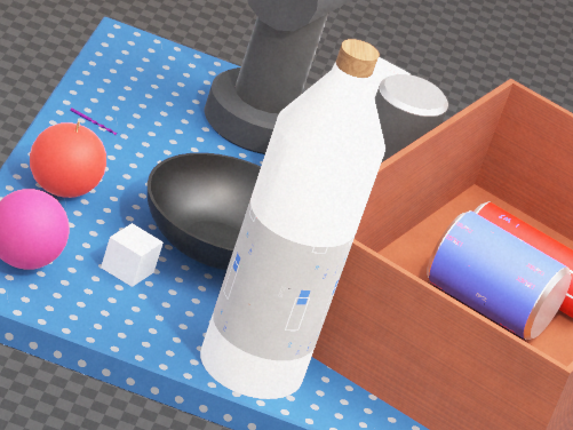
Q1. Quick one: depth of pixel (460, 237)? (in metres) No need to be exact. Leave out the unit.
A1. 2.2

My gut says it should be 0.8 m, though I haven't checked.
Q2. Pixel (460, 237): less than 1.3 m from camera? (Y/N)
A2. N.

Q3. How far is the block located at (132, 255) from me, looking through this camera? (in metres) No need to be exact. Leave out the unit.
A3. 2.1

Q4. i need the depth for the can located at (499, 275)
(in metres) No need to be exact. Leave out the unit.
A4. 2.2

